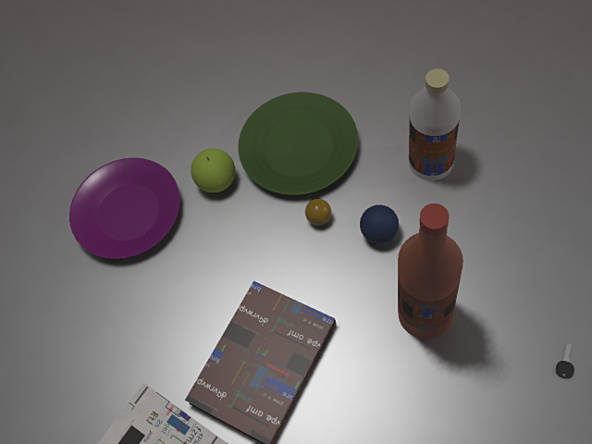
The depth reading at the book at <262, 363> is 101.2cm.
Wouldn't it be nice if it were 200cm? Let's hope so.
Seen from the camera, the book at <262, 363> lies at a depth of 101.2cm.
